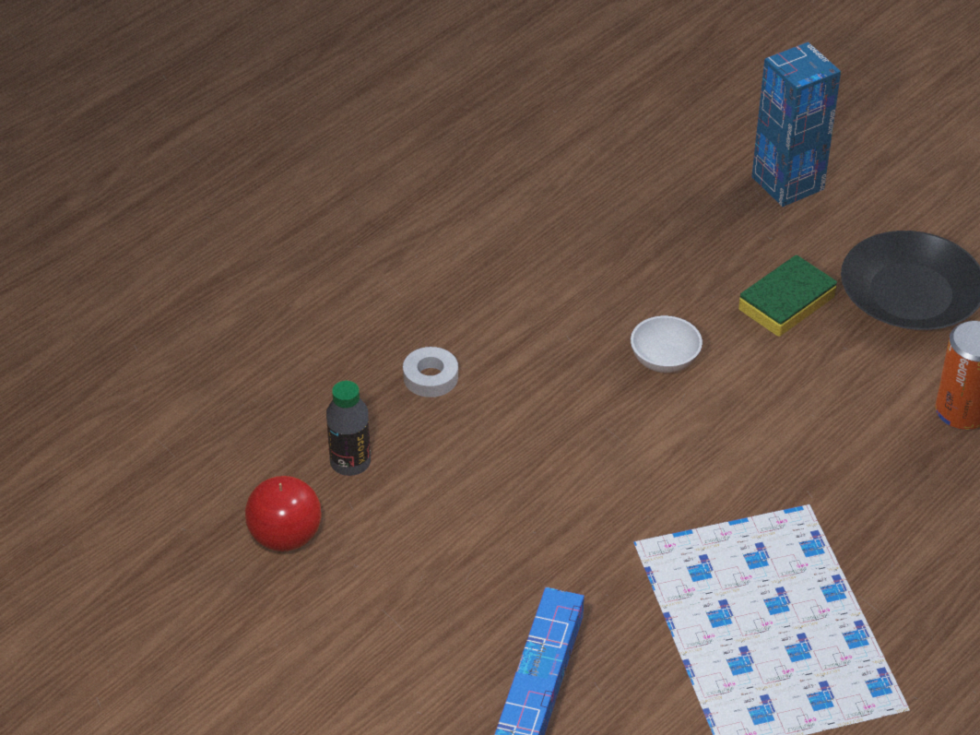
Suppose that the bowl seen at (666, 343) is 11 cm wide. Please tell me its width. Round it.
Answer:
It's 11 cm, as stated.
